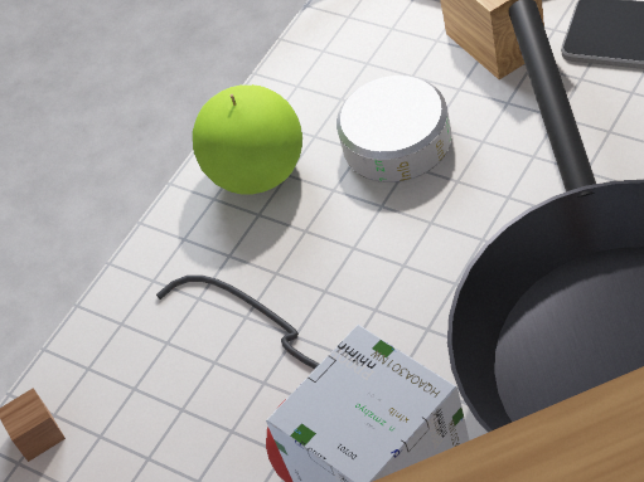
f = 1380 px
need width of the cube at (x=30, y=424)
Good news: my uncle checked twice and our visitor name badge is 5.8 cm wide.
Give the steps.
Depth ≈ 93.7 cm
Edges: (10, 437), (49, 413)
Size in the image = √((49 − 10)² + (437 − 413)²) = 46 px
Real size = depth × size in the image / focal length = 93.7 × 46 / 1380 = 3.1 cm
